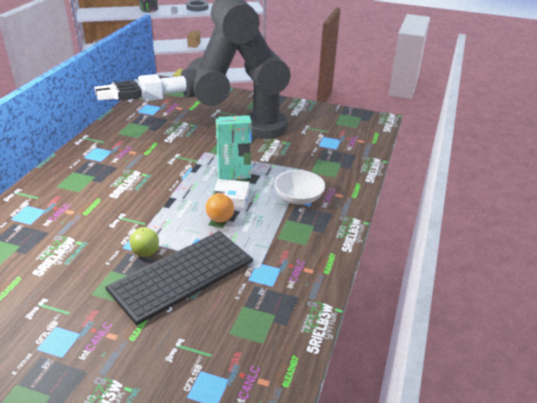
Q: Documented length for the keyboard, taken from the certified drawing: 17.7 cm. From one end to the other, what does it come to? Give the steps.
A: Physical size = 17.7 cm (your figure)
So the length is 17.7 cm.
